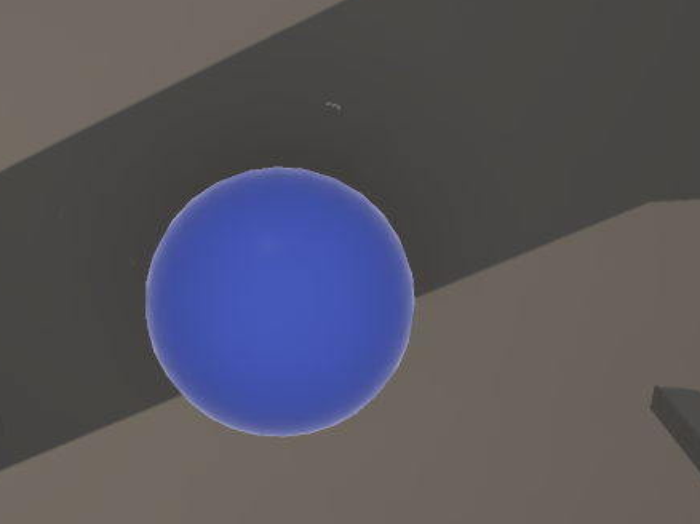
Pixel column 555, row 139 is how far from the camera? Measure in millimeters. Maybe 167 millimetres.
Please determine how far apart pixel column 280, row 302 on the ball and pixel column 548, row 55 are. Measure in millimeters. About 91 millimetres, straight-line.
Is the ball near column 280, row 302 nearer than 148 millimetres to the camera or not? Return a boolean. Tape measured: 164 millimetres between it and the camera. false
